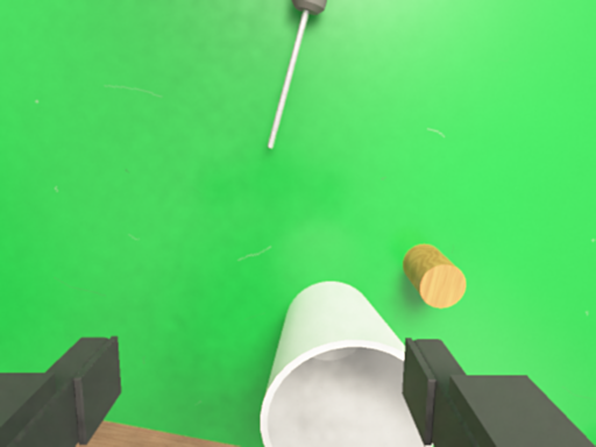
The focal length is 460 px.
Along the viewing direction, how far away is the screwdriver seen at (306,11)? 10 in
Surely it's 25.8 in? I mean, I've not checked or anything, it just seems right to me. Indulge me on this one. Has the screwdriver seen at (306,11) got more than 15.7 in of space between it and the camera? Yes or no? no
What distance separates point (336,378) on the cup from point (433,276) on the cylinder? 3.7 in
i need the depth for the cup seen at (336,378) 11.8 in
